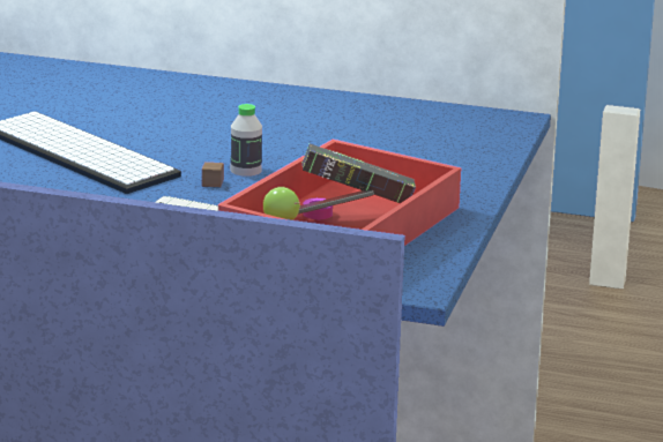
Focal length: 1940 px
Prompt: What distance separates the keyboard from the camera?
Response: The keyboard is at a depth of 3.59 metres.

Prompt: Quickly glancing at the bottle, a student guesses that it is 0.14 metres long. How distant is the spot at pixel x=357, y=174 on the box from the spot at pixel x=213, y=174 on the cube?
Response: A string stretched from the spot at pixel x=213, y=174 on the cube to the spot at pixel x=357, y=174 on the box would measure 0.3 metres.

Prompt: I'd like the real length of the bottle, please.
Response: The true length of the bottle, not its pixel size, is 0.13 metres.

